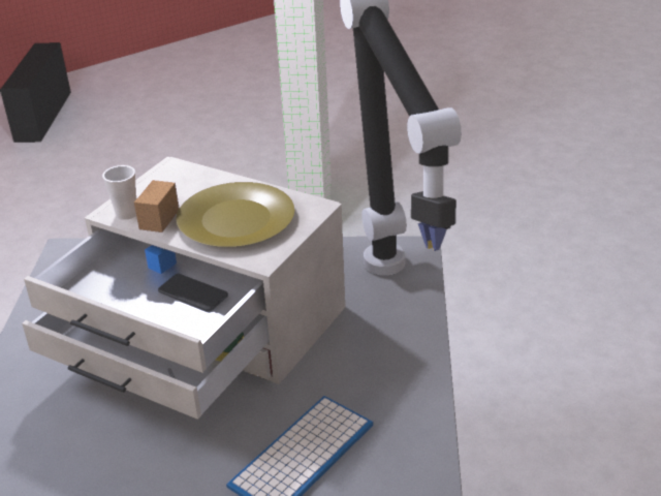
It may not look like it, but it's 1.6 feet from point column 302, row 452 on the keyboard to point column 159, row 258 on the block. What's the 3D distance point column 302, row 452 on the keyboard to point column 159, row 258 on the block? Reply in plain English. I'll go with the given 1.6 feet.
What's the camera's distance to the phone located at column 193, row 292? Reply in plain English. It's 6.1 feet away.
